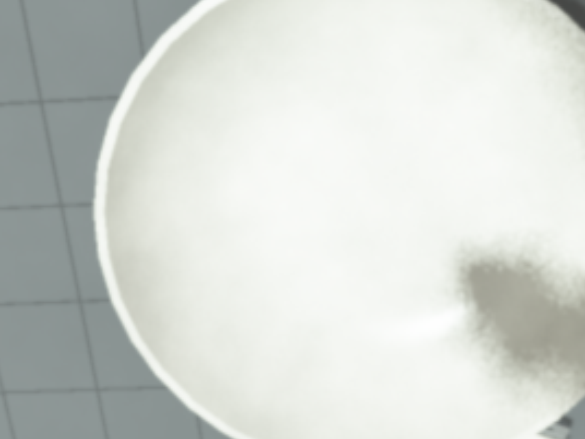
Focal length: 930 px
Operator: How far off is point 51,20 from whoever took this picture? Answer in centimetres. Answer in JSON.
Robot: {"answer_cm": 32.5}
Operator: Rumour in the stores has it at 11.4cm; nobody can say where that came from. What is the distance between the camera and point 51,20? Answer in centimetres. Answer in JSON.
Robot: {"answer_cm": 32.5}
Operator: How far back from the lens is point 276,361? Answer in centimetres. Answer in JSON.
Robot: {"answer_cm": 34.2}
